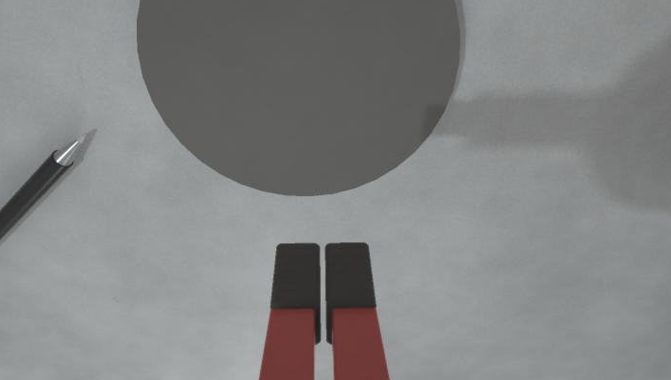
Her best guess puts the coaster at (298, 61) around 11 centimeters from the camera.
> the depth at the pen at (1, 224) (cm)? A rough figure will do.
approx. 17 centimeters
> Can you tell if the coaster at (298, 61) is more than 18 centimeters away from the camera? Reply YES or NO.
NO
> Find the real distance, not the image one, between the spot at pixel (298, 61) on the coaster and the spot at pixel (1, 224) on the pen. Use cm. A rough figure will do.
approx. 13 centimeters
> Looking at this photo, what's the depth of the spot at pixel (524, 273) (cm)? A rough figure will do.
approx. 20 centimeters
